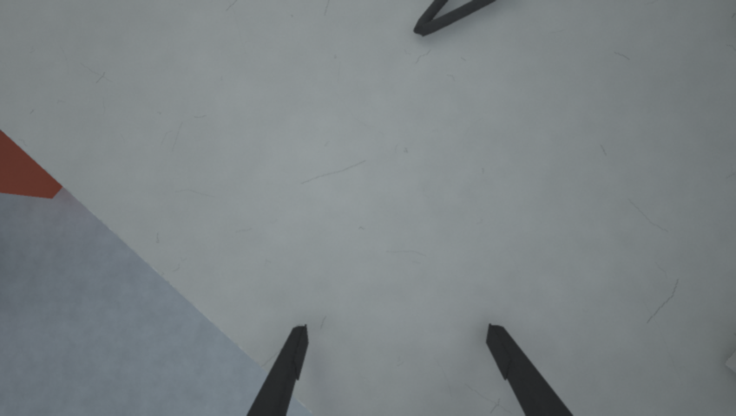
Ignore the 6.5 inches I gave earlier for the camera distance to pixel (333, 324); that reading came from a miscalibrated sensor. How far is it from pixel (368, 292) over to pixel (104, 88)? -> approx. 6.8 inches
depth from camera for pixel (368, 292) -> approx. 4.9 inches
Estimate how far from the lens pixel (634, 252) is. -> approx. 4.7 inches
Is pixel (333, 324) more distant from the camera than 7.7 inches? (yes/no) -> no
